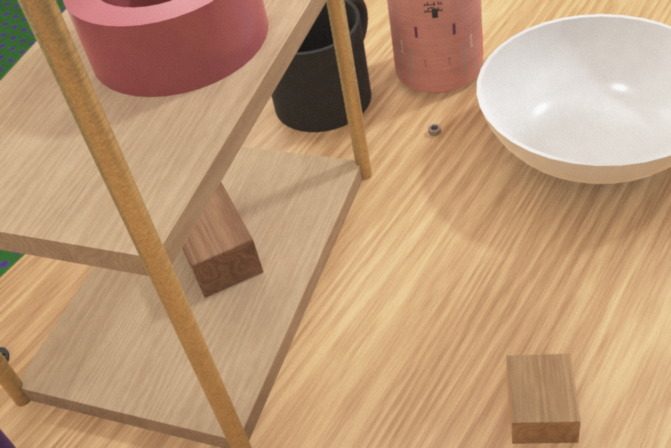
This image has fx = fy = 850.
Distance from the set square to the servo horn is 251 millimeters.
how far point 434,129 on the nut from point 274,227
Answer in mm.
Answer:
170 millimeters.
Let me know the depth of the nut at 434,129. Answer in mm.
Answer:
717 millimeters.
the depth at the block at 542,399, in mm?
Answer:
501 millimeters.
